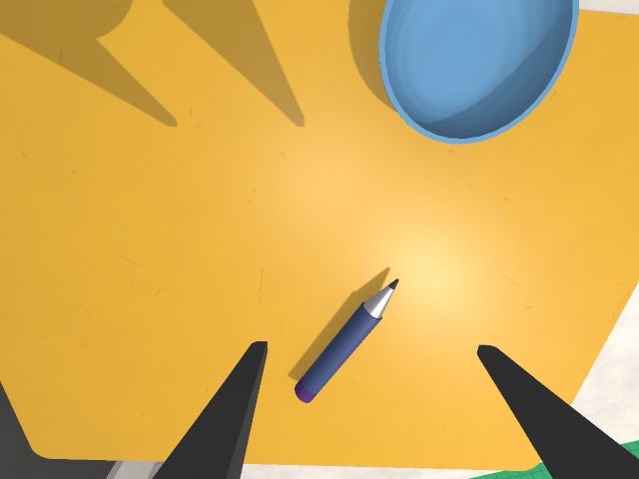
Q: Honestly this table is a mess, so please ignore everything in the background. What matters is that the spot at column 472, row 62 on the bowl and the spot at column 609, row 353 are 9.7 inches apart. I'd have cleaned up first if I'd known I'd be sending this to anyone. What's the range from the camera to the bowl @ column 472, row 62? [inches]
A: 5.5 inches
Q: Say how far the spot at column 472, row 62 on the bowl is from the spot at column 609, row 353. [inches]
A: 9.7 inches
